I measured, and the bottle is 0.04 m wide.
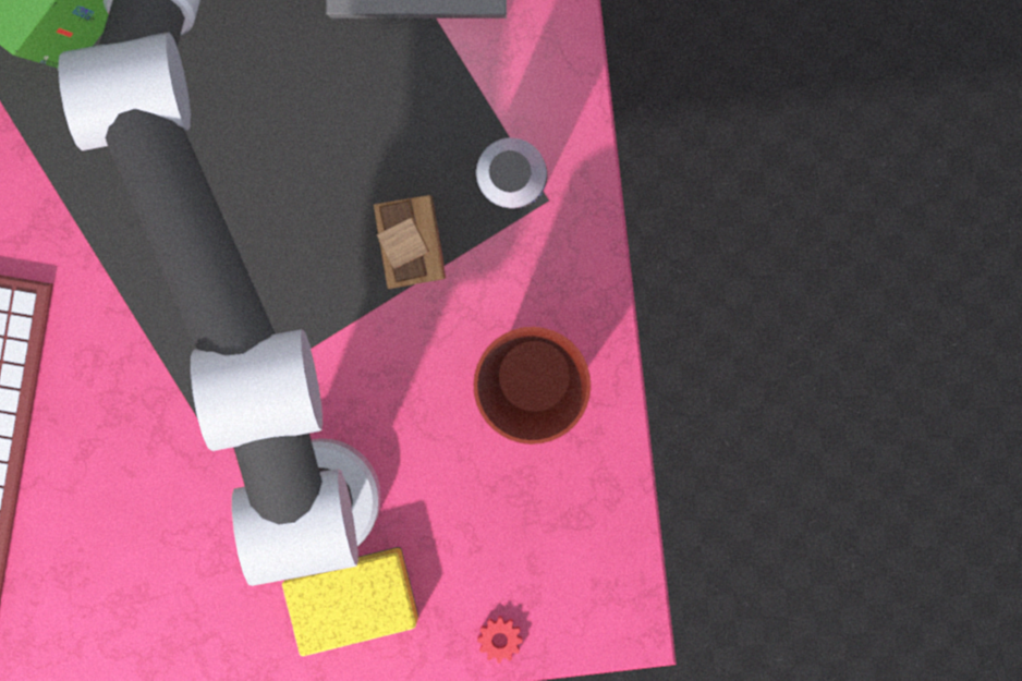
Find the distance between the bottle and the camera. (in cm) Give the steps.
Actual span ≈ 4.0 cm (given)
Edge pixels: (477, 173), (547, 173)
Apparent span = 547 - 477 = 70 px
Focal length ≈ 2400 px
Depth = focal length × actual span / apparent span = 2400 × 4.0 / 70 = 137.1 cm
